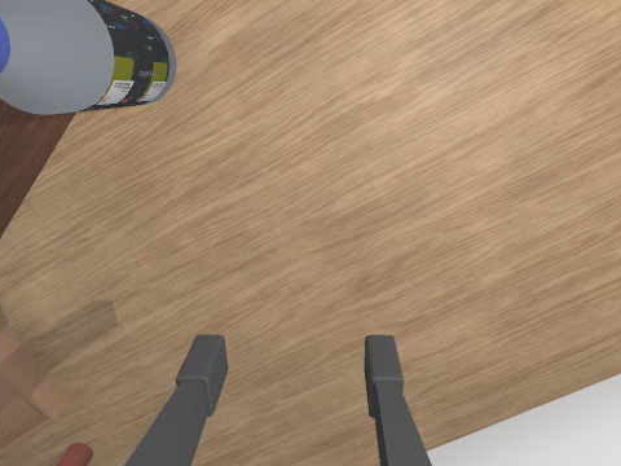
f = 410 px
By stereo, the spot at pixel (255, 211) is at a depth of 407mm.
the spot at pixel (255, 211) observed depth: 407mm
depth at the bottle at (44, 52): 212mm
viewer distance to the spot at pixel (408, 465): 91mm
